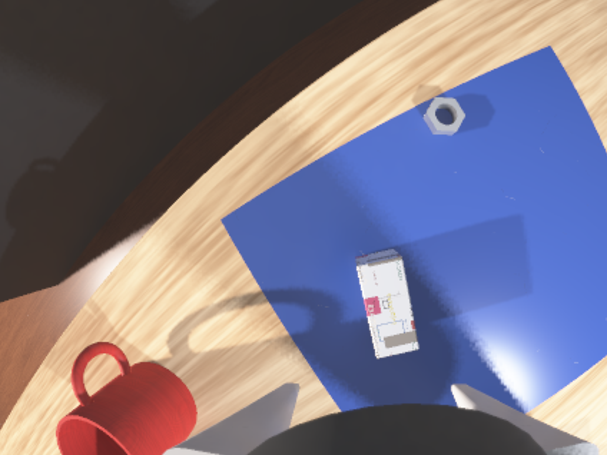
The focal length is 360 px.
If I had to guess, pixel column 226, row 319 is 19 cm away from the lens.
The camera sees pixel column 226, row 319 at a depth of 27.8 cm.
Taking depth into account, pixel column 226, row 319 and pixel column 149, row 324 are 7.6 cm apart.
